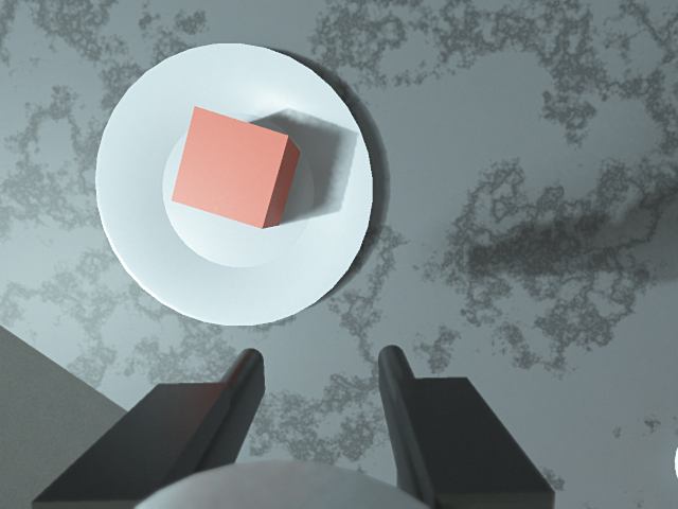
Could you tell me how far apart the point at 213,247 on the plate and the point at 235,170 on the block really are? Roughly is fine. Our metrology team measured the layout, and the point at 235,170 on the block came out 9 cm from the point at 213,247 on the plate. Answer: 9 cm
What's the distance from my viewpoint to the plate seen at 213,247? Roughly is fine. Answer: 29 cm
